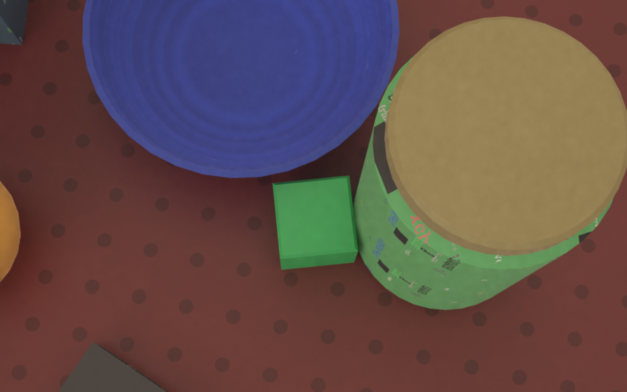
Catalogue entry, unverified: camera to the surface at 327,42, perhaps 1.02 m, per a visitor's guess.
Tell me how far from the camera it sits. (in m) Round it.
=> 0.47
